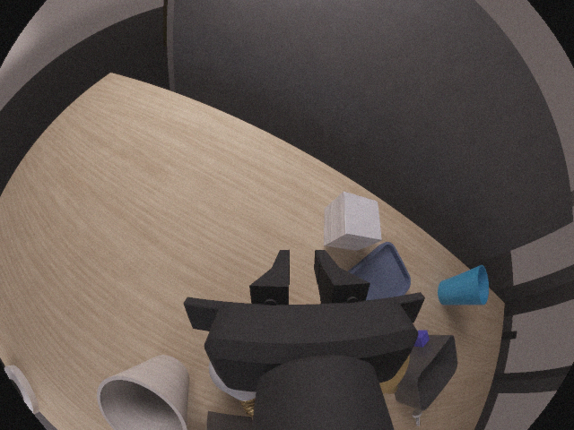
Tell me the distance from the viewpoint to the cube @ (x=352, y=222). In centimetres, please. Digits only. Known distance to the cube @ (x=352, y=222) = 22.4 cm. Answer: 22.4
